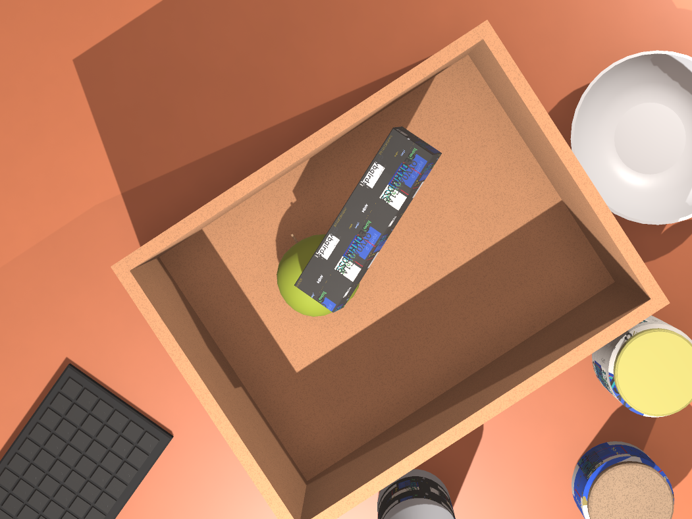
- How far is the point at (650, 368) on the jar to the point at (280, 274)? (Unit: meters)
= 0.37
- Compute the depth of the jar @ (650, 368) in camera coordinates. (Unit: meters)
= 1.59
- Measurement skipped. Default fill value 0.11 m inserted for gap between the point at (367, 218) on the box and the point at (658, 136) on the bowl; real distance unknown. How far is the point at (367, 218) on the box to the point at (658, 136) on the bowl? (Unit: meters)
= 0.34
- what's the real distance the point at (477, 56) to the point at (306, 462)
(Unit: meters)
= 0.45
